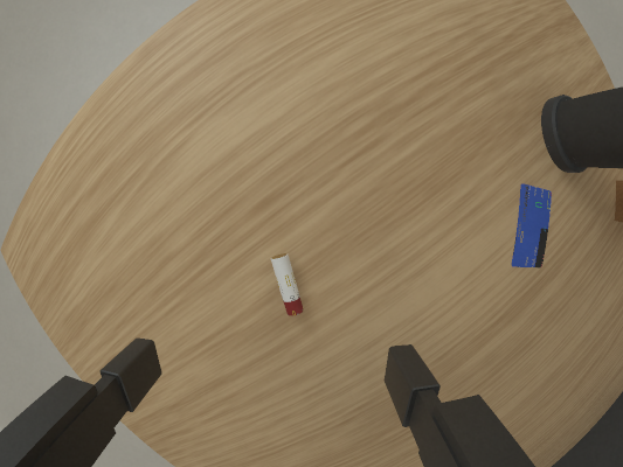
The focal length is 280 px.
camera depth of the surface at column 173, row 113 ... 8 in
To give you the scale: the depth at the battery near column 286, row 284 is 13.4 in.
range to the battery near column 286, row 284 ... 13.4 in
